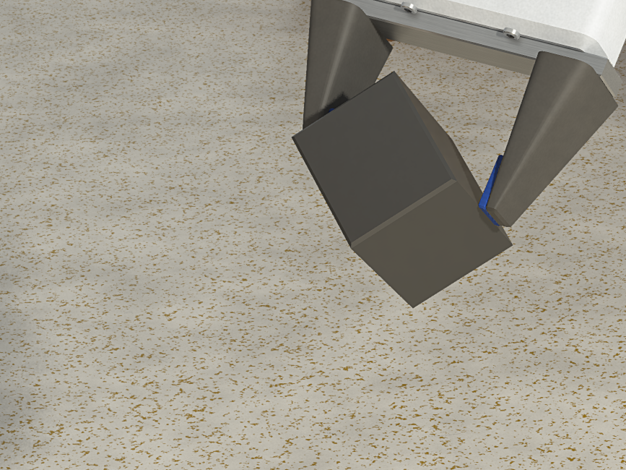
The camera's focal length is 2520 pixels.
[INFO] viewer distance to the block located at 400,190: 696 millimeters
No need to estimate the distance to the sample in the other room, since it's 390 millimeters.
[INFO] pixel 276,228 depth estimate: 1450 millimeters
